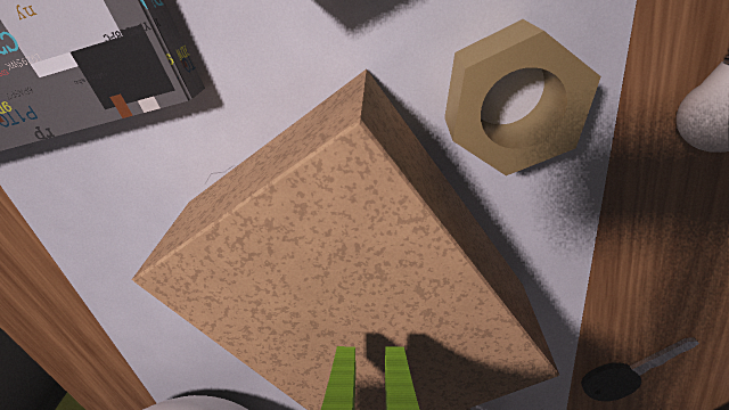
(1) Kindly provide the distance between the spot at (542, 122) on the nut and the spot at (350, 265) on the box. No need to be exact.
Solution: ~3 inches
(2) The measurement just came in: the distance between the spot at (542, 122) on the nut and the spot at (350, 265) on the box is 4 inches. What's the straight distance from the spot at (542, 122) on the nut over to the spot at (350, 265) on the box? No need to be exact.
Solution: 4 inches
